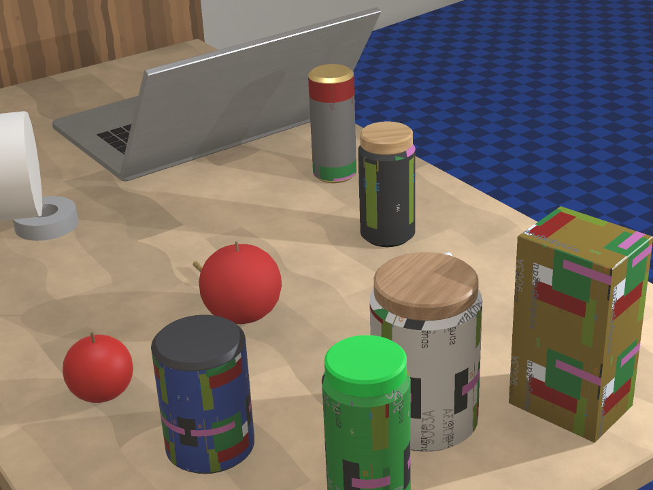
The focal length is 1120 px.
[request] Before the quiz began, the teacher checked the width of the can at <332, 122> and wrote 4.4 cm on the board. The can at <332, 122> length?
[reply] 12.1 cm.
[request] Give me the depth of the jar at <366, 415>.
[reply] 67.2 cm.
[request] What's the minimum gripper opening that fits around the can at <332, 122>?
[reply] 4.4 cm.
